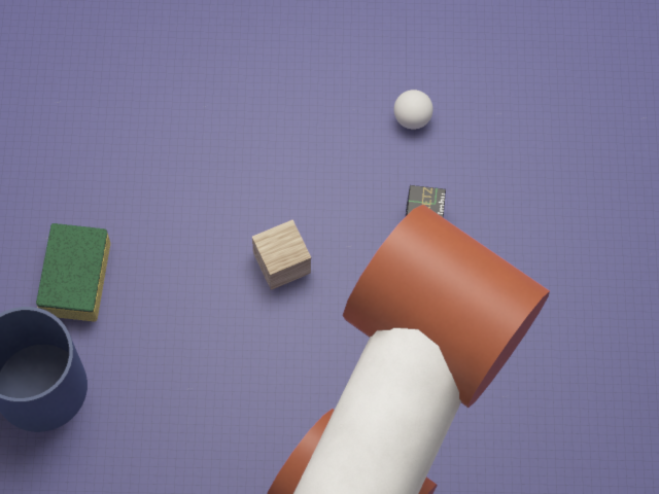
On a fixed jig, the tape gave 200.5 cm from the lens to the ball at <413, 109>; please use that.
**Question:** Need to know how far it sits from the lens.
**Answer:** 200.5 cm

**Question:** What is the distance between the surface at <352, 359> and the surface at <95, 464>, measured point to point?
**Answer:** 34.5 cm

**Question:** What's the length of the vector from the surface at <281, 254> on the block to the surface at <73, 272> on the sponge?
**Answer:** 26.2 cm

